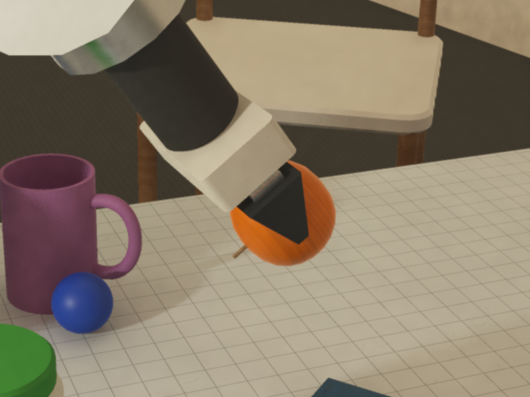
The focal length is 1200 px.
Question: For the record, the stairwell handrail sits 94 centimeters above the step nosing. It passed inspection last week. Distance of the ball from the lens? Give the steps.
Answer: Physical span ≈ 4.1 cm
Edge pixels: (51, 303), (112, 303)
Apparent span = 112 − 51 = 61 px
Distance from the camera = focal length × physical span / apparent span = 1200 × 4.1 / 61 = 80.7 cm
